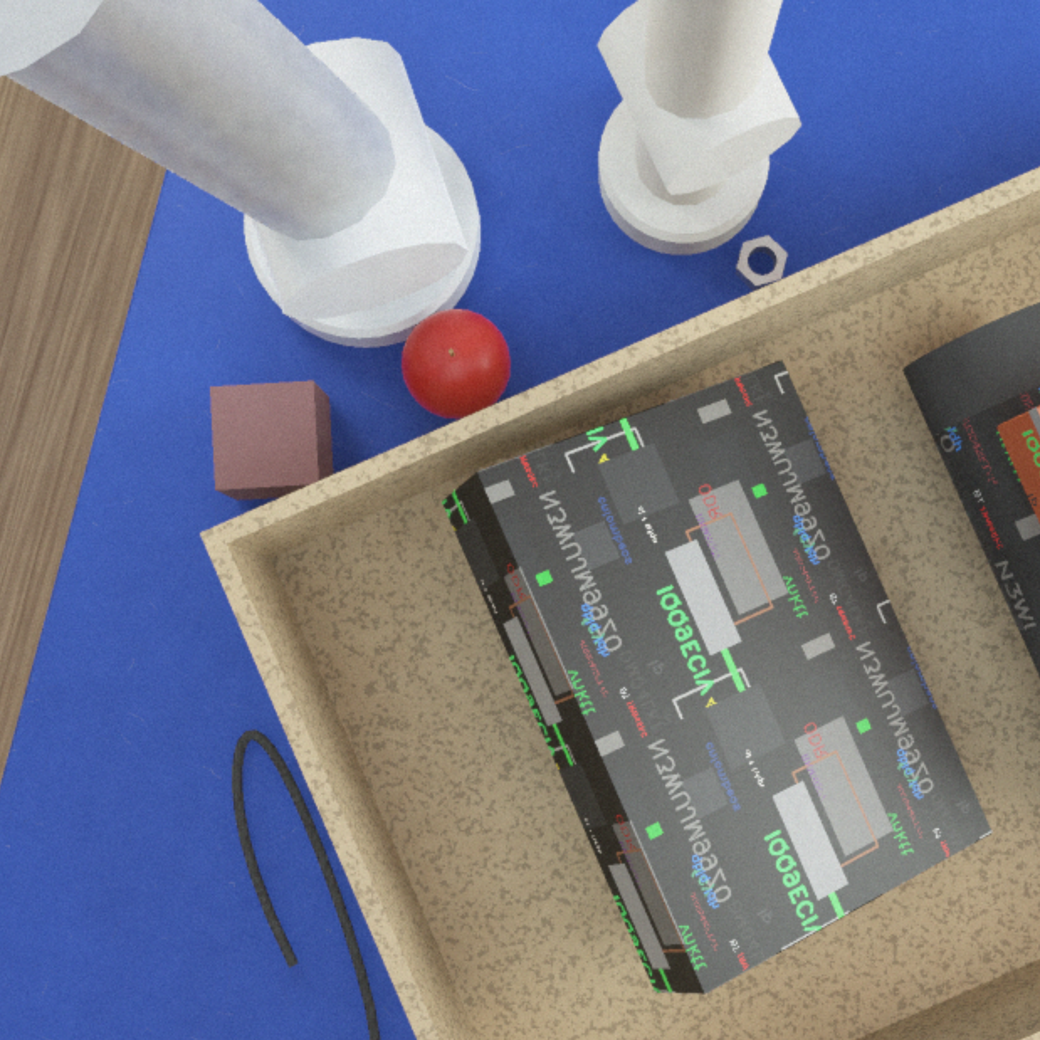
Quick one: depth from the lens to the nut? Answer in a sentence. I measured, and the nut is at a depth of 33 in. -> Along the camera's viewing axis, the nut is 33 in out.
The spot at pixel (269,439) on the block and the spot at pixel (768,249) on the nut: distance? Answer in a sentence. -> The Euclidean distance from the spot at pixel (269,439) on the block to the spot at pixel (768,249) on the nut measures 10.7 in.
